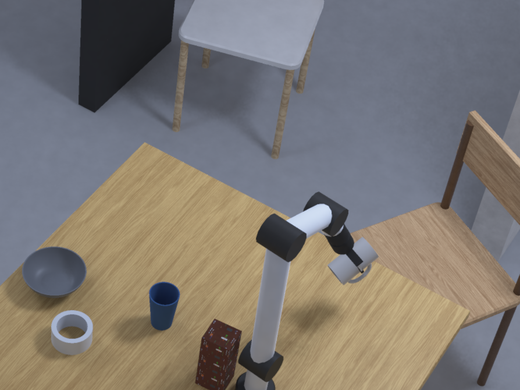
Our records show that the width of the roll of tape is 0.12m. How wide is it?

0.12m.

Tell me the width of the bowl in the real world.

About 0.2m.

